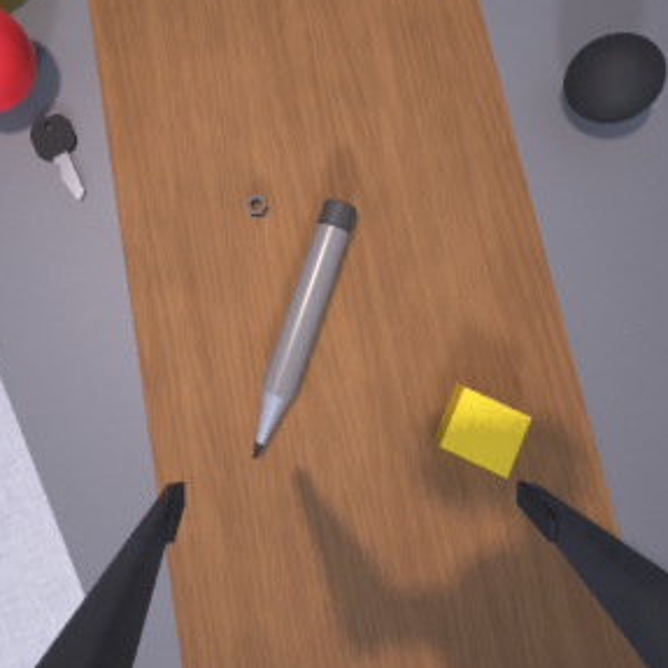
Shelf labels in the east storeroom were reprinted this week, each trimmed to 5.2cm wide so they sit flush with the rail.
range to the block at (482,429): 25.7cm
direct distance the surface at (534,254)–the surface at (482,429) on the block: 8.6cm
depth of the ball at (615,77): 23cm
